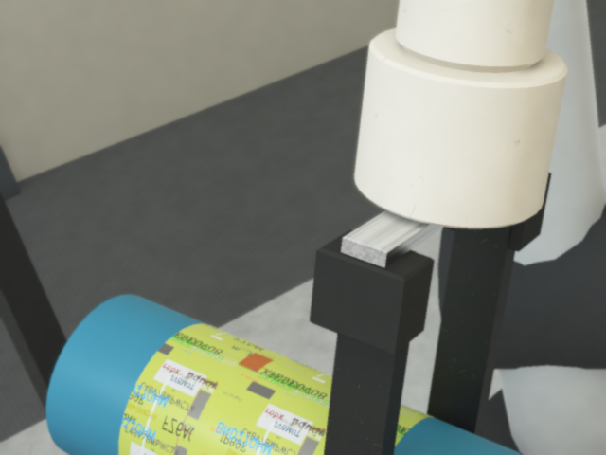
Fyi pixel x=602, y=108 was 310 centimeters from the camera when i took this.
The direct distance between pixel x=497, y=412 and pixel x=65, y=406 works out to 46 centimeters.
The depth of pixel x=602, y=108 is 310 centimeters.
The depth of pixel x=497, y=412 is 89 centimeters.
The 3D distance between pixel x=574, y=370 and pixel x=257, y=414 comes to 37 centimeters.
